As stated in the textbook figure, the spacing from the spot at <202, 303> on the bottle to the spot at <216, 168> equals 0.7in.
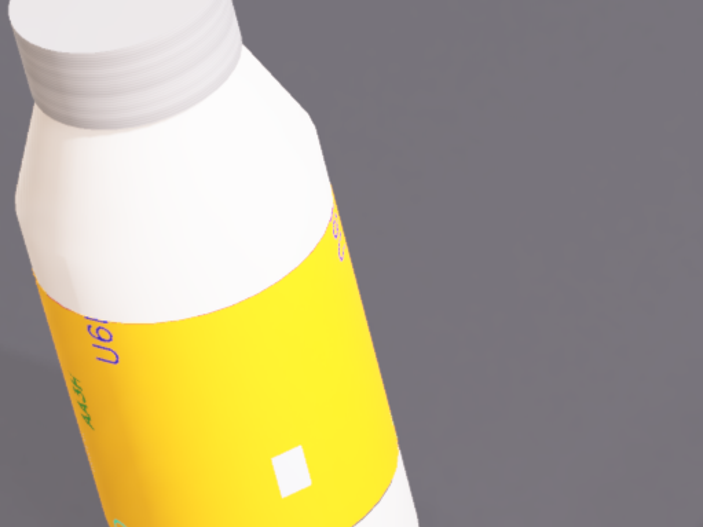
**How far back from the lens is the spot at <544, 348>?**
36.7in

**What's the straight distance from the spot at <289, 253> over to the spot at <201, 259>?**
0.5in

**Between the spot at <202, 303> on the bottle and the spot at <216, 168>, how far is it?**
0.7in

